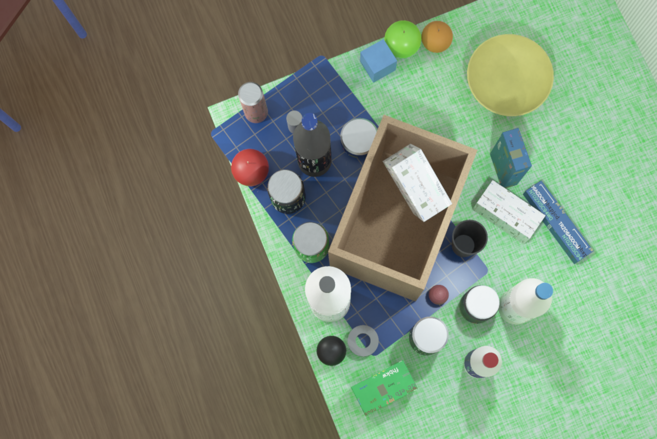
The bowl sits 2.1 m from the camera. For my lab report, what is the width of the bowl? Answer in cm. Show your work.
Depth: about 210.0 cm (as stated)
Opposite edges: (467, 75), (553, 75)
Span in the image = 553 - 467 = 86 px
Focal length: about 920 px
Physical span = depth * span in the image / focal length = 210.0 * 86 / 920 = 19.6 cm
